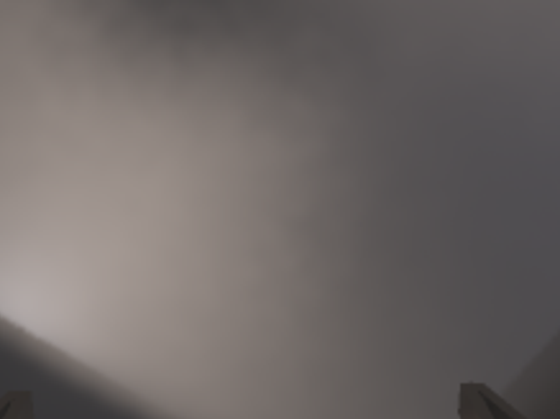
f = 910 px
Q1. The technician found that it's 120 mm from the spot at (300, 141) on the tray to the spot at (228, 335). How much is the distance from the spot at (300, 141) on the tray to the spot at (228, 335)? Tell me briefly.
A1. From what you told me, 120 mm.

